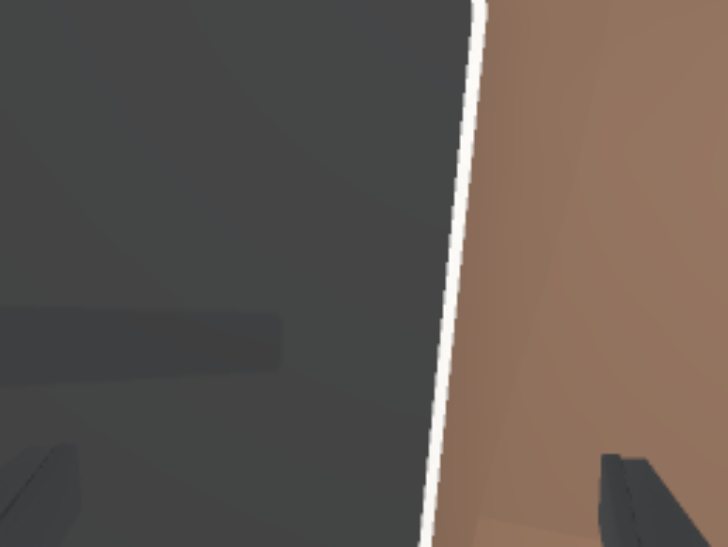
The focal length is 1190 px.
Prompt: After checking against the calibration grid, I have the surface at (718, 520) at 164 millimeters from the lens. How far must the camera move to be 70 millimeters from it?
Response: 94 millimeters

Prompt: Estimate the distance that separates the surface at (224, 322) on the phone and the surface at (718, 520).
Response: 73 millimeters

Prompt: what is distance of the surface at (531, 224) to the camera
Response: 150 millimeters

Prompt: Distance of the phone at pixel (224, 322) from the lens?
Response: 151 millimeters

